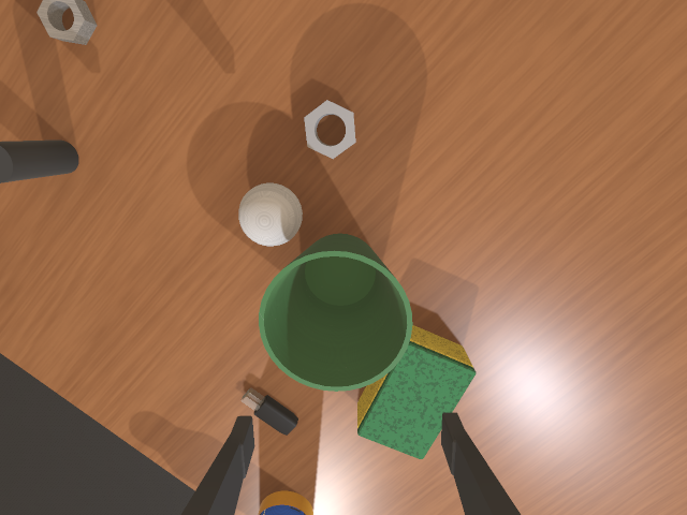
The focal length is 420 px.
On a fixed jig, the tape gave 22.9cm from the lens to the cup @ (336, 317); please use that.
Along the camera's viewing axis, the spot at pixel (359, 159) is 21.9cm out.
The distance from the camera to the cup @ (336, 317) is 22.9cm.
